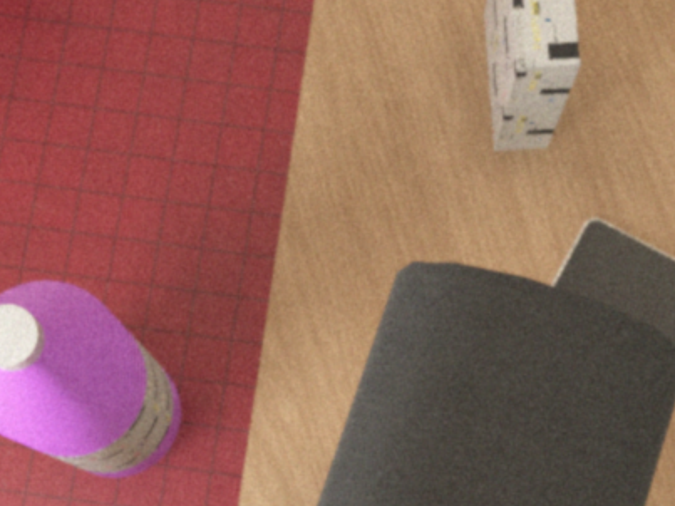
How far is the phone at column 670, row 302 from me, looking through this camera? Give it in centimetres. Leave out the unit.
99.8
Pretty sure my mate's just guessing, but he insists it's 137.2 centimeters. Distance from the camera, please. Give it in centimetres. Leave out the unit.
99.8
